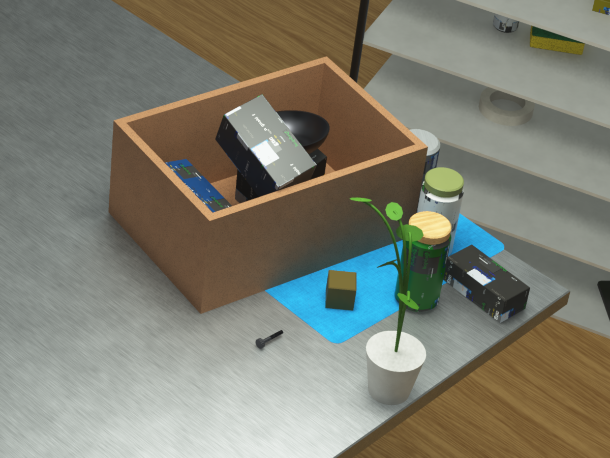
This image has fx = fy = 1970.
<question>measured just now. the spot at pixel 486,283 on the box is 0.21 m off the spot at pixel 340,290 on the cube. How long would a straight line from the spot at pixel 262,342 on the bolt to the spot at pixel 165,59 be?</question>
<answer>roughly 0.7 m</answer>
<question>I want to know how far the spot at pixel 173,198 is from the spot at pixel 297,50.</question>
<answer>roughly 2.1 m</answer>
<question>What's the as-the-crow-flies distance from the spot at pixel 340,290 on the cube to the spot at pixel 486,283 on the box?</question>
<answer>0.21 m</answer>
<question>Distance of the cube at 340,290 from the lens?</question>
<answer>roughly 2.76 m</answer>
